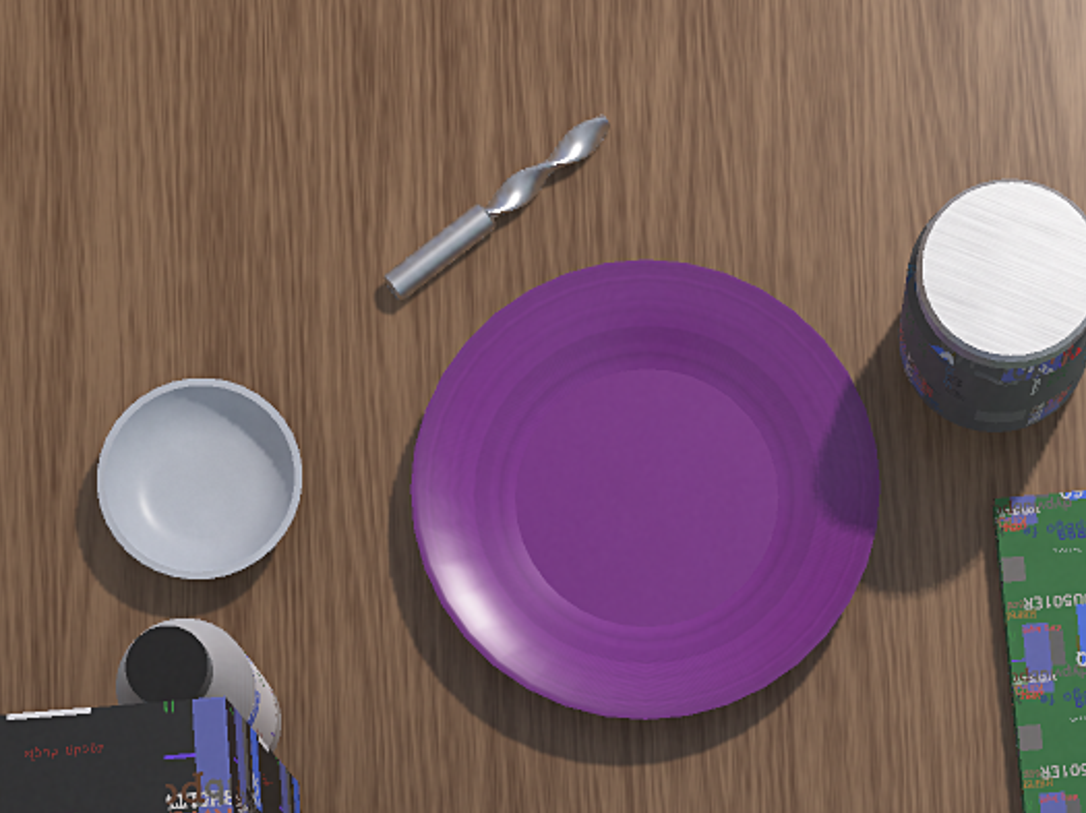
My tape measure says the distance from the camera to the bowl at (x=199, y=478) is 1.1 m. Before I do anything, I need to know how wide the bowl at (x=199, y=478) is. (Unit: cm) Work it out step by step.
Distance = 110.0 cm (your figure)
Opposite edges: (98, 478), (300, 478)
Apparent span = 300 - 98 = 202 px
Focal length ≈ 3890 px
Real span = distance × apparent span / focal length = 110.0 × 202 / 3890 = 5.7 cm
